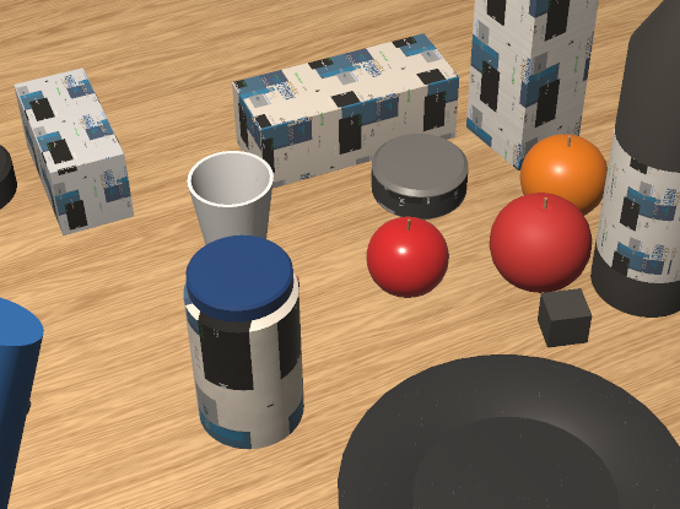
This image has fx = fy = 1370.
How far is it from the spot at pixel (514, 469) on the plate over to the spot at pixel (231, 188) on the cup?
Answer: 347 millimetres.
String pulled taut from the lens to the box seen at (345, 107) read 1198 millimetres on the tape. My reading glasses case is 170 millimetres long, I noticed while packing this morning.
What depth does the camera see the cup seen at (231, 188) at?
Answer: 1159 millimetres.
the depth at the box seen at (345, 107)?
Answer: 1198 millimetres.
